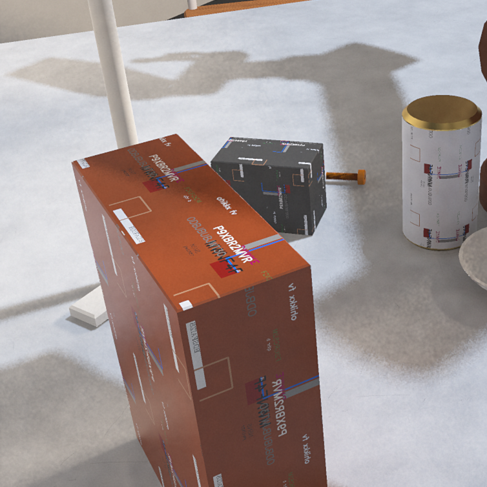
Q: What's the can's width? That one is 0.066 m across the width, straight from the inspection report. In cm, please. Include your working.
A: Real span = 6.6 cm (your figure)
There's nothing to calculate: the width is 6.6 cm.
